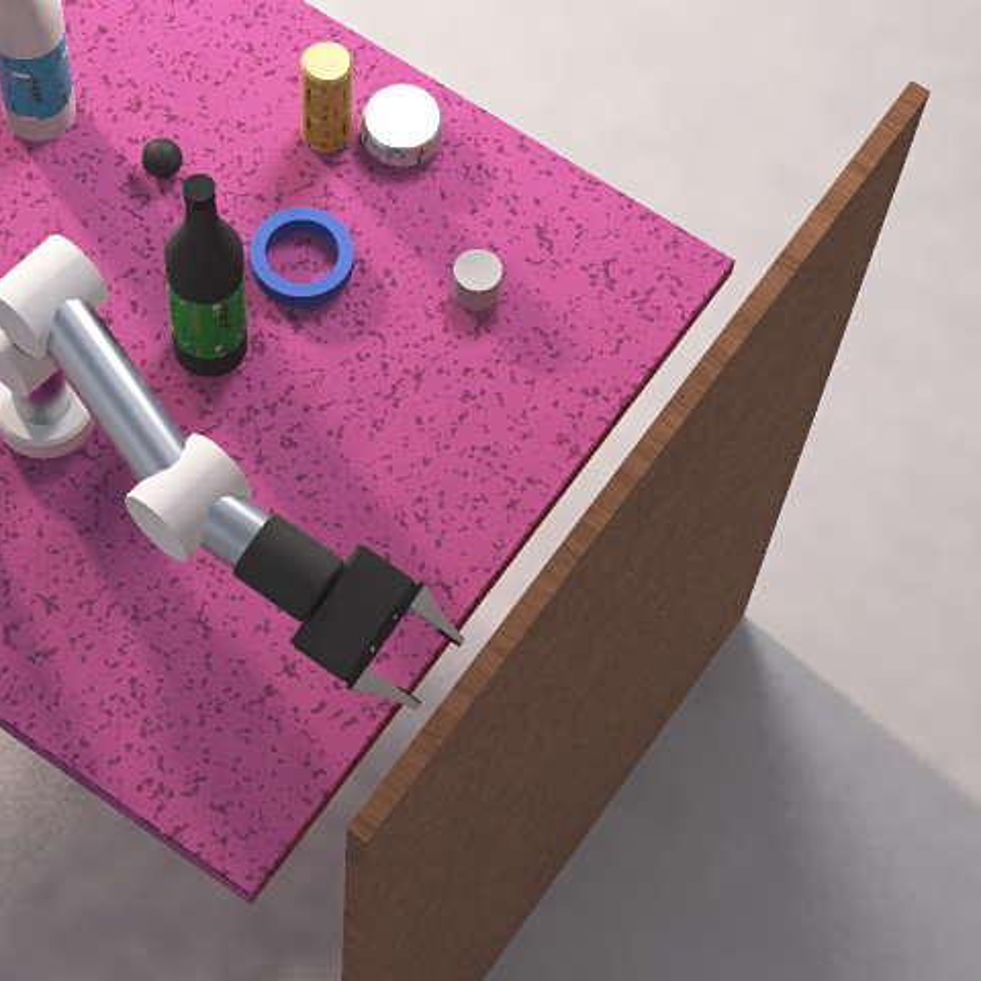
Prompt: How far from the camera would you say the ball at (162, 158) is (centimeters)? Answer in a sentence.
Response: In camera coordinates, the ball at (162, 158) has a depth of 287 cm.

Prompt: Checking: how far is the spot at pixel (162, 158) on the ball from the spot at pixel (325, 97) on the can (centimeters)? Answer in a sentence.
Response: In the real scene, the spot at pixel (162, 158) on the ball and the spot at pixel (325, 97) on the can are separated by 18 cm, point to point.

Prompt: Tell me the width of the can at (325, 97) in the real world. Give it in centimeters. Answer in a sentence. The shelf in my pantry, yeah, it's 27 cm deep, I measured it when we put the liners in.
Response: The span of the can at (325, 97) from edge to edge is 5 cm.

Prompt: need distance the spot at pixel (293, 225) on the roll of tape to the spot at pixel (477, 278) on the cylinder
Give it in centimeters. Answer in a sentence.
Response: The Euclidean distance from the spot at pixel (293, 225) on the roll of tape to the spot at pixel (477, 278) on the cylinder measures 20 cm.

